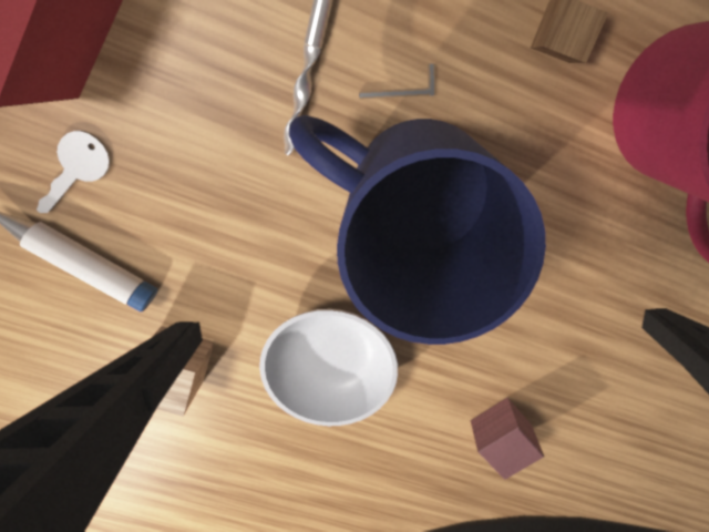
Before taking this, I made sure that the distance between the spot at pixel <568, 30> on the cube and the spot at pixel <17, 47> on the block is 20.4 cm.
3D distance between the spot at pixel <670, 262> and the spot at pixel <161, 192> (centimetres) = 26.6
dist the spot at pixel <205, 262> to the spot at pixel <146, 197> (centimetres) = 4.2
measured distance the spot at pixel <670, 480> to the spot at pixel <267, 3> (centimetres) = 36.5
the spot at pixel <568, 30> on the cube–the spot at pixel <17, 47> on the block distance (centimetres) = 20.4
